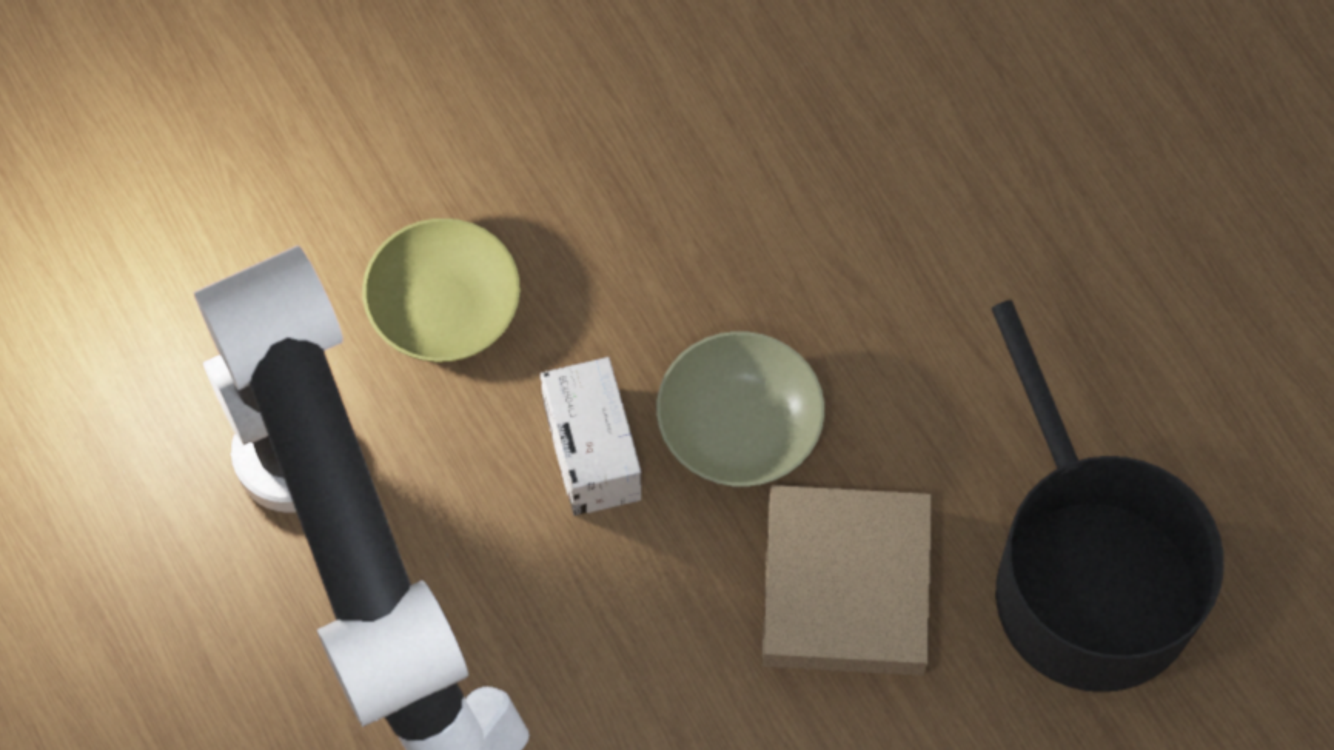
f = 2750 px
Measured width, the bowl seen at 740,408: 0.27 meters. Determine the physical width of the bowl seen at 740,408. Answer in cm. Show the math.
True span ≈ 27.0 cm (your figure)
So the width is 27.0 cm.
